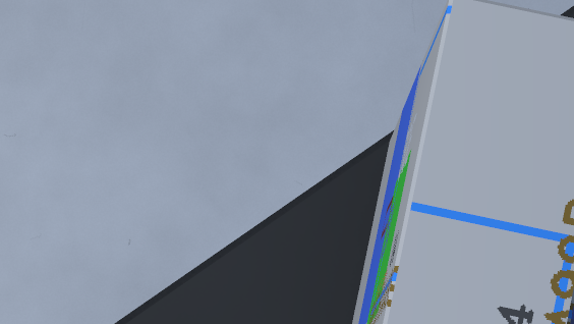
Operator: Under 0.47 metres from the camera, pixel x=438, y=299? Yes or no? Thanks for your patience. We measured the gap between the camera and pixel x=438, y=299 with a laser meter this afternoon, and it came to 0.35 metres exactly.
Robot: Yes.
